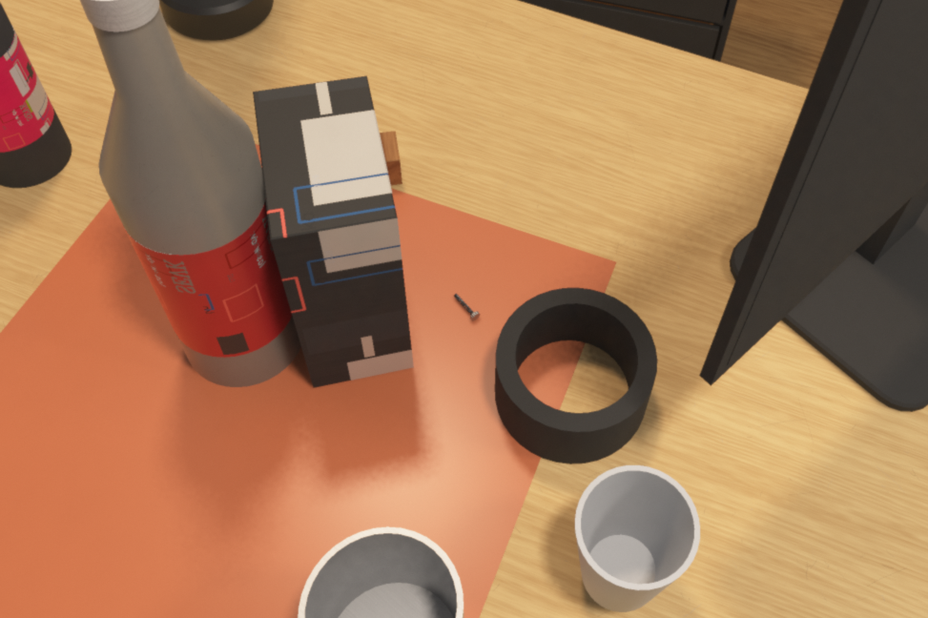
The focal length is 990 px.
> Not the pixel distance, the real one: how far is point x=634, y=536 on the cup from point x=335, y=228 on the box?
Around 25.6 centimetres.
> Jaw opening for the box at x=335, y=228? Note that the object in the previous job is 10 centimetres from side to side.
6.4 centimetres
